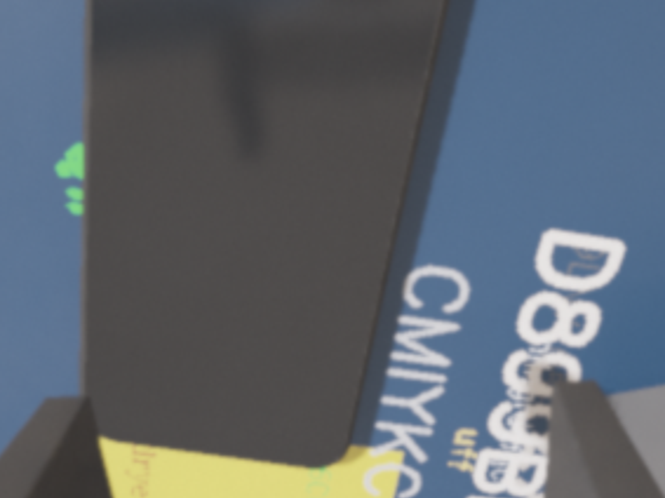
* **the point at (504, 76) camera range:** 0.183 meters
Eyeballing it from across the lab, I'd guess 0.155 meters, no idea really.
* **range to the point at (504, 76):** 0.183 meters
